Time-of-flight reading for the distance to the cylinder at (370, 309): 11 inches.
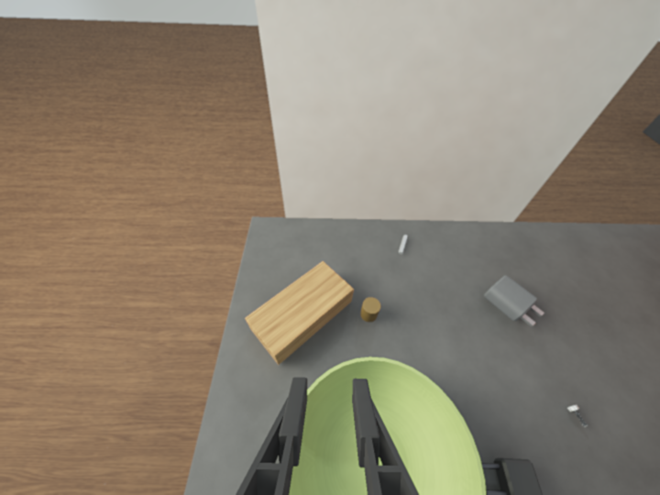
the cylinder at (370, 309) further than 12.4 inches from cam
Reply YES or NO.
NO.
